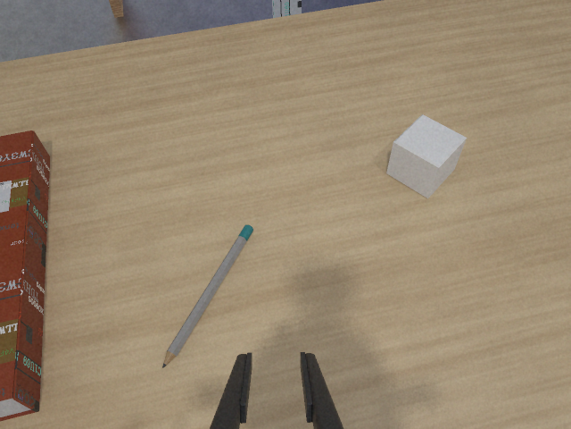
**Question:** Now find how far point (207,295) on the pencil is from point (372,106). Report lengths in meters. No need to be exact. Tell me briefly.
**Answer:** That's roughly 0.23 m.

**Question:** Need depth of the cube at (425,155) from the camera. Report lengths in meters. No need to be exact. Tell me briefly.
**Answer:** It's about 0.36 m away.

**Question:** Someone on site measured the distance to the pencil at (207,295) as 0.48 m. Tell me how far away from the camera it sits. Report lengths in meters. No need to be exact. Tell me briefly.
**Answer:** That's given as 0.48 m.

